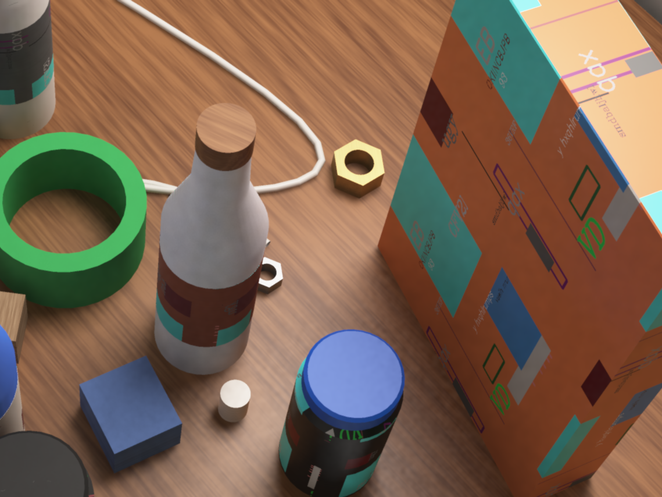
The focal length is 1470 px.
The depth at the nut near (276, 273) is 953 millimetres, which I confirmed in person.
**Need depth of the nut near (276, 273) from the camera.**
That's 953 millimetres.

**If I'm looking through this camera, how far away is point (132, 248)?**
That's 917 millimetres.

